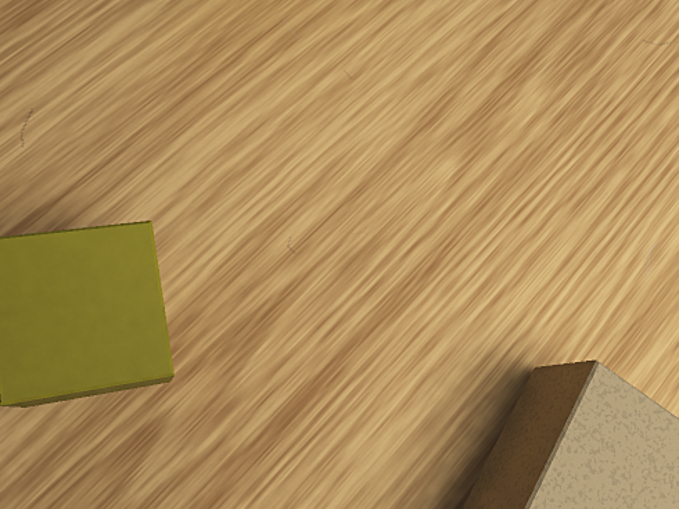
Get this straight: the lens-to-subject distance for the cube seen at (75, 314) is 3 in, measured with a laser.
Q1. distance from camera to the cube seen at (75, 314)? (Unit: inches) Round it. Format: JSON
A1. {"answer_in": 3}

